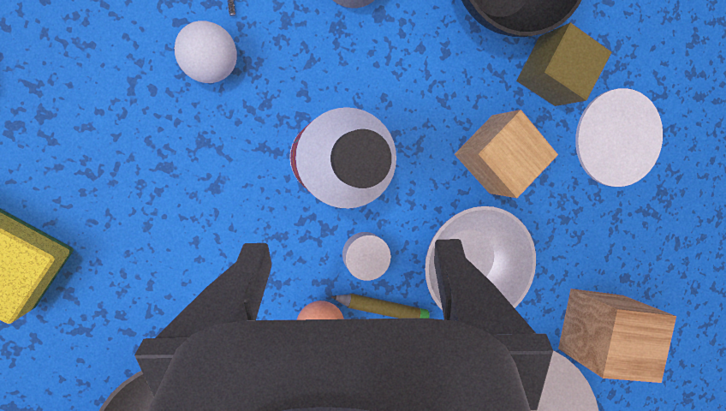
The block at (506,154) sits 35.3 cm from the camera.
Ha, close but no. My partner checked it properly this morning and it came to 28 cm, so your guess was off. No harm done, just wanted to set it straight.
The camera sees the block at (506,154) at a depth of 28 cm.
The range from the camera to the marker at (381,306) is 30.5 cm.
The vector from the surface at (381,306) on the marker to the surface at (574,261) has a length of 15.5 cm.
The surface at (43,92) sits 26 cm from the camera.
